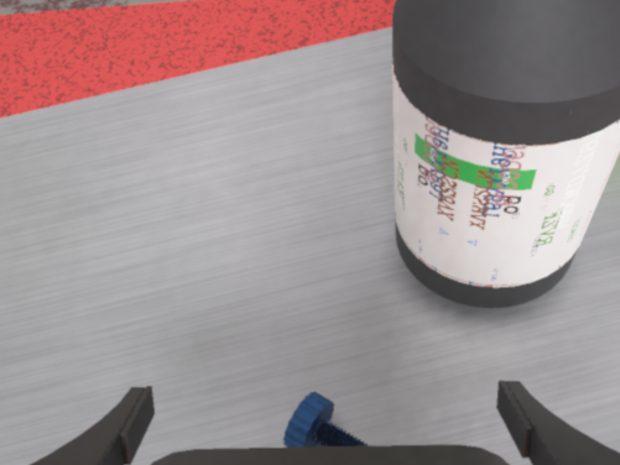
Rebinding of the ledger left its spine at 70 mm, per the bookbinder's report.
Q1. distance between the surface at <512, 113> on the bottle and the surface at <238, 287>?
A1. 129 mm.

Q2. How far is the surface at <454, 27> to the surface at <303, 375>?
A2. 124 mm.

